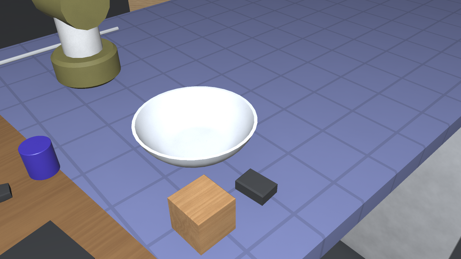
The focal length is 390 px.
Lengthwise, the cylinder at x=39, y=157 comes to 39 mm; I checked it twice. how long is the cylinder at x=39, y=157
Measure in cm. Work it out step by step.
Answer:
True size ≈ 3.9 cm (given)
So the length is 3.9 cm.
